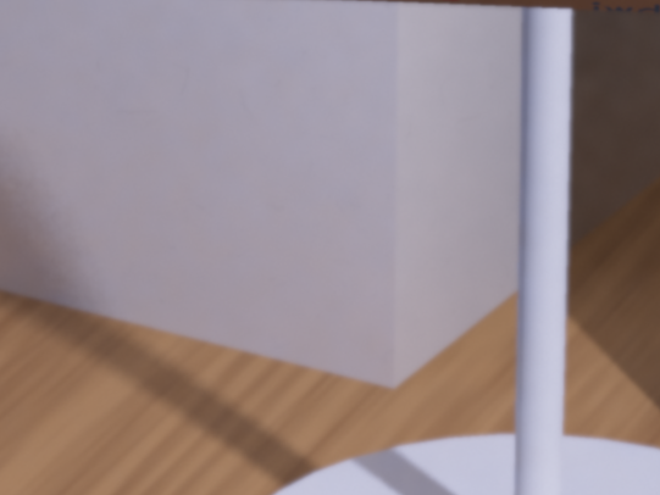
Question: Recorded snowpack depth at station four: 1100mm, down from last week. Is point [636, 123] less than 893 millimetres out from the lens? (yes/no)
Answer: No

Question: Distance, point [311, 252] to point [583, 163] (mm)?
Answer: 92

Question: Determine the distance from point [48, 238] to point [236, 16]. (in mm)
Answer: 79

